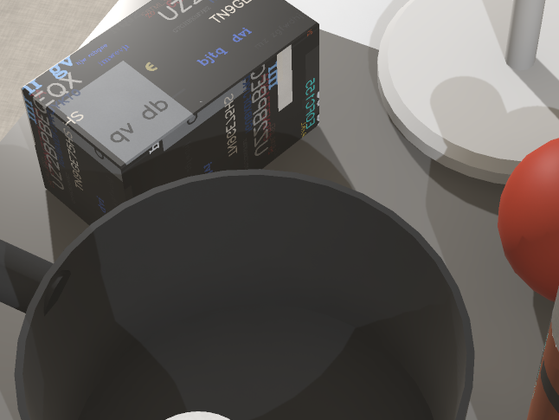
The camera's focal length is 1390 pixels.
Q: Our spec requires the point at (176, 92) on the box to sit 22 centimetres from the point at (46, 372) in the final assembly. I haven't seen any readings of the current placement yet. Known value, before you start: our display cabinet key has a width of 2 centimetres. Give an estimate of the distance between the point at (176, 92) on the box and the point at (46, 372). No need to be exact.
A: 14 centimetres
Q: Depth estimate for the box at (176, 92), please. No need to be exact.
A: 63 centimetres
